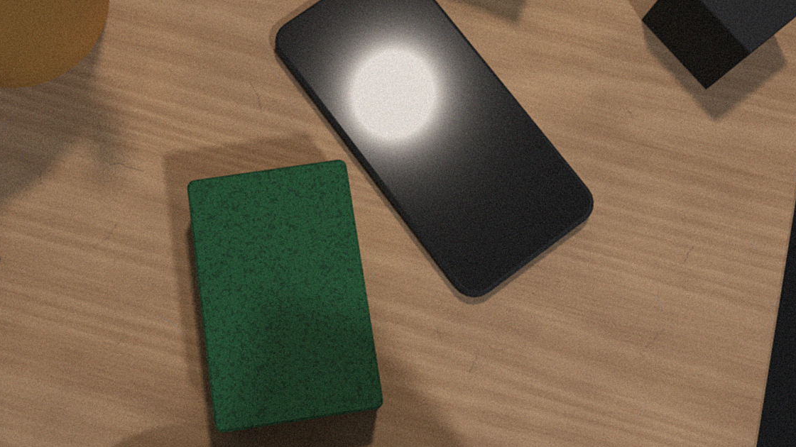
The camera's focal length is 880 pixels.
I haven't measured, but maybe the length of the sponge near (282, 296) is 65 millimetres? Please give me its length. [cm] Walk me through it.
Distance from the camera ≈ 33.7 cm
Edges: (262, 170), (300, 420)
Apparent size = √((300 − 262)² + (420 − 170)²) = 253 px
Real size = distance from the camera × apparent size / focal length = 33.7 × 253 / 880 = 9.7 cm
